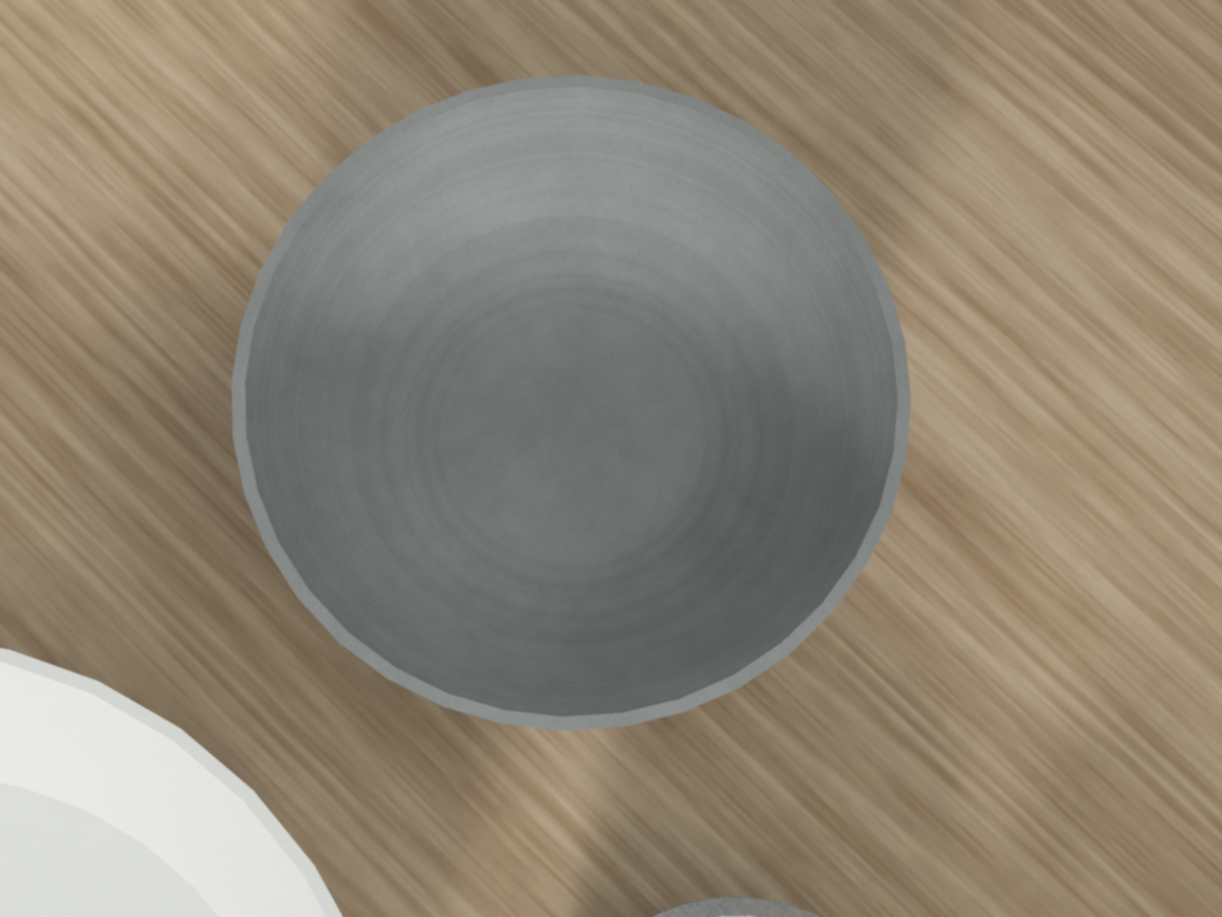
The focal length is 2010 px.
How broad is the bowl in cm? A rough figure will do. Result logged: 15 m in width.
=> That 15 m doesn't fit this picture. I'd estimate 15 cm.
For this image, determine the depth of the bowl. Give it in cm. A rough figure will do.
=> Approximately 50 cm.
